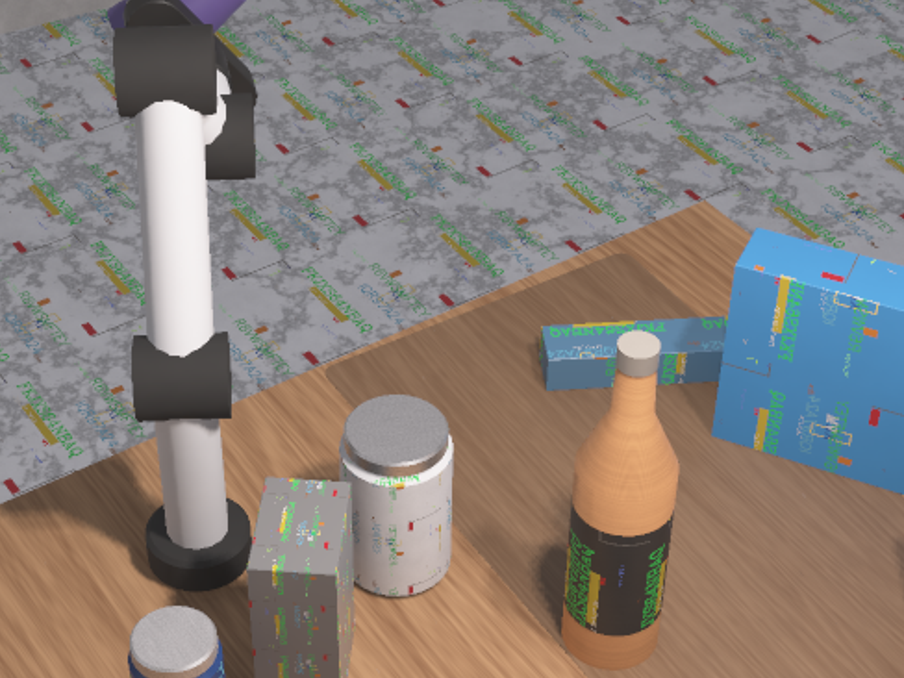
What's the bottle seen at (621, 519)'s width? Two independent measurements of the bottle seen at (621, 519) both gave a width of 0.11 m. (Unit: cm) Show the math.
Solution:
Actual size ~ 11.0 cm, as given
There's nothing to calculate: the width is 11.0 cm.
